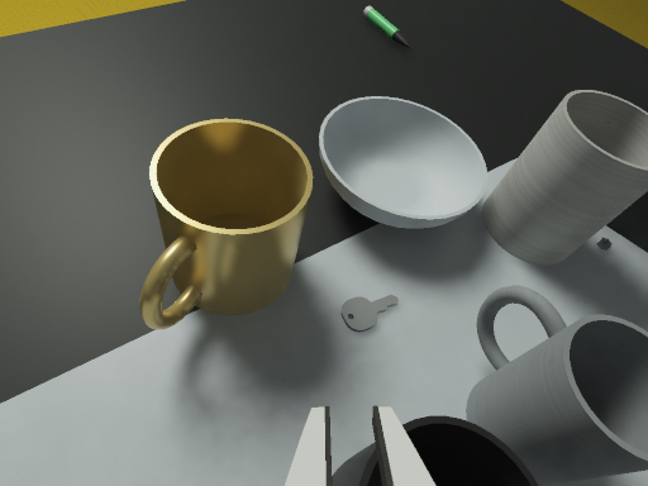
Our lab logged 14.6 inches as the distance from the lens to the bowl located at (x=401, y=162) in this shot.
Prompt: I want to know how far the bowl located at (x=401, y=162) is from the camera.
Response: 14.6 inches.

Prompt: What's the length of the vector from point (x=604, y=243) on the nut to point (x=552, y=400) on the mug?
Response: I get 9.3 inches.

